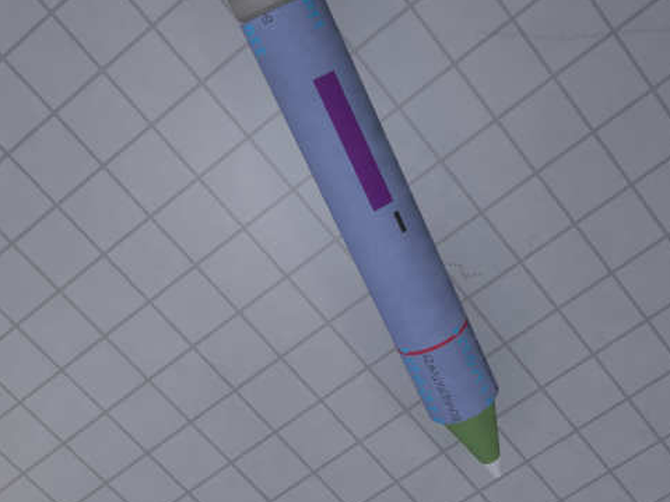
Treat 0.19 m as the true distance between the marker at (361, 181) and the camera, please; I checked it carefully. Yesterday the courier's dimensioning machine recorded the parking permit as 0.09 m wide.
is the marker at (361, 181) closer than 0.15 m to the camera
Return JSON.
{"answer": false}
